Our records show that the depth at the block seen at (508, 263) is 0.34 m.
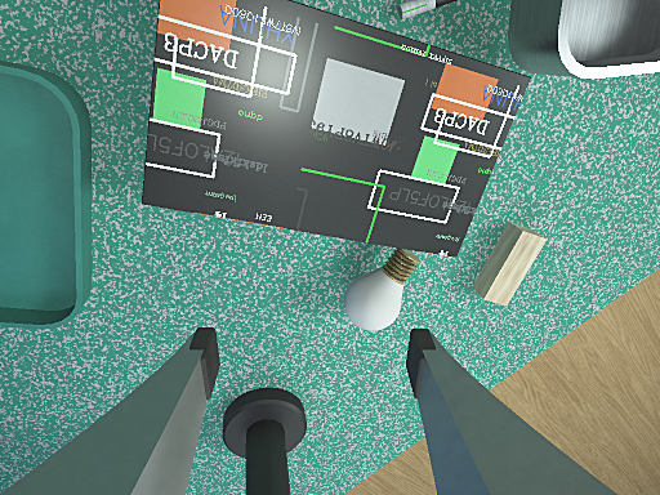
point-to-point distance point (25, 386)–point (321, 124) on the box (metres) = 0.312
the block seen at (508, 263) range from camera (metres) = 0.34
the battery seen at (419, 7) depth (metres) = 0.258
